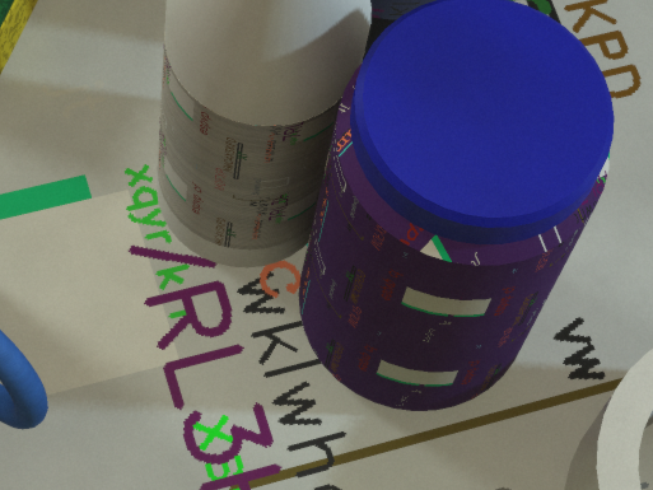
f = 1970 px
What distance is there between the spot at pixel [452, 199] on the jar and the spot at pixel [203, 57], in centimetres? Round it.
9 cm.
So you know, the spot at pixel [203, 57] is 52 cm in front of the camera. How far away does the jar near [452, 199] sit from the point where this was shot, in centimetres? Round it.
49 cm.
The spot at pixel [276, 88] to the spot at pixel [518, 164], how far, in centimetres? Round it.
7 cm.
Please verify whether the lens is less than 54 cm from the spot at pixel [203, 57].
Yes.
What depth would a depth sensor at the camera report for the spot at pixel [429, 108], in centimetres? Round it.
50 cm.
